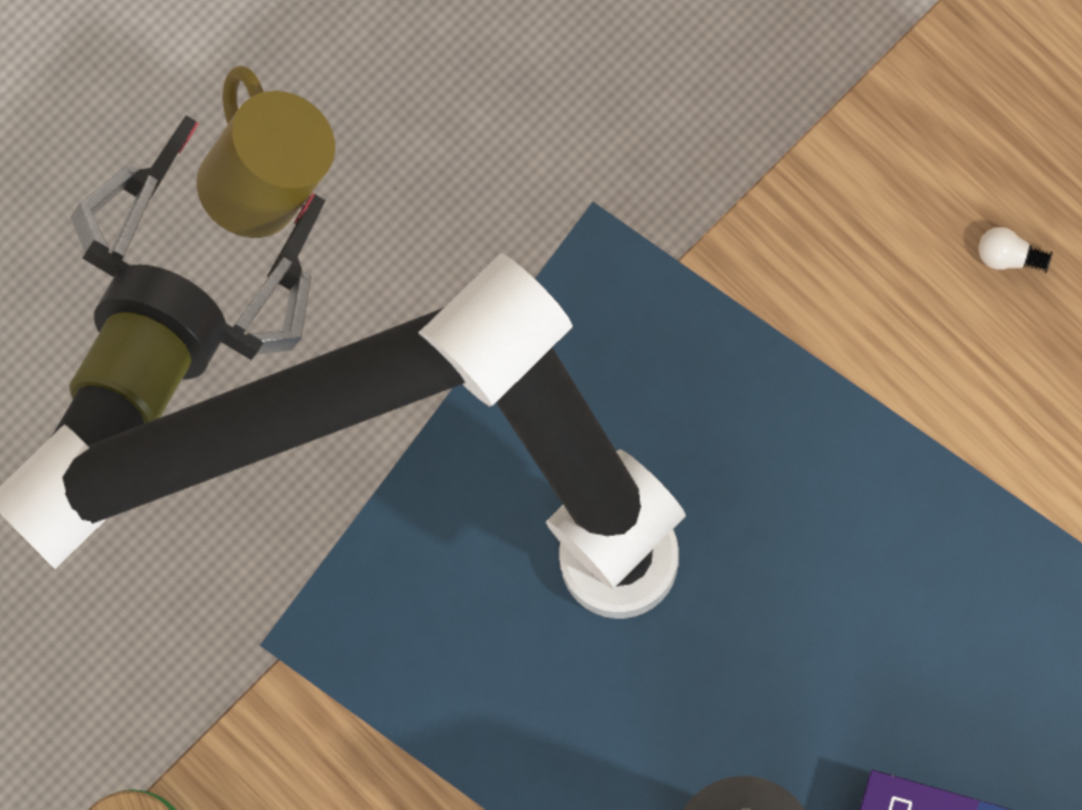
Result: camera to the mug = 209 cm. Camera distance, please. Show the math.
Distance = 209.0 cm (as stated)
So the depth is 209.0 cm.
